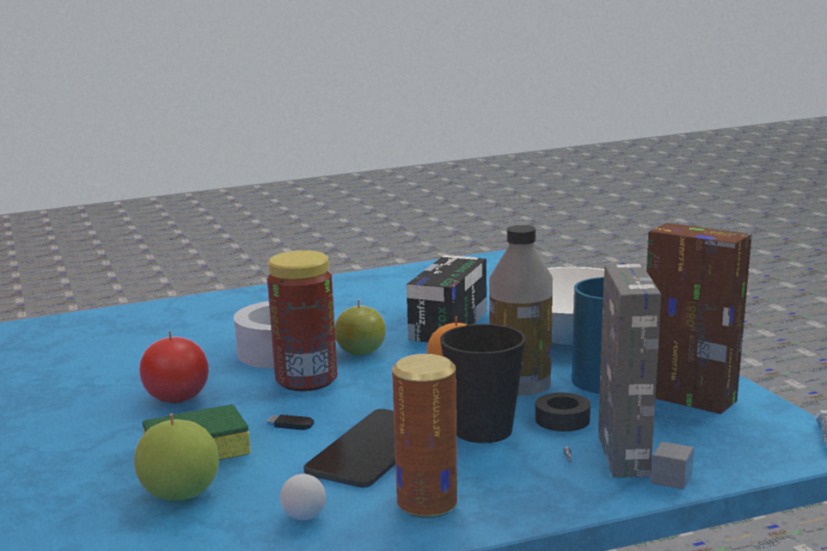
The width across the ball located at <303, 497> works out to 3.8 cm.
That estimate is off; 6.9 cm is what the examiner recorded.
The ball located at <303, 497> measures 6.9 cm across.
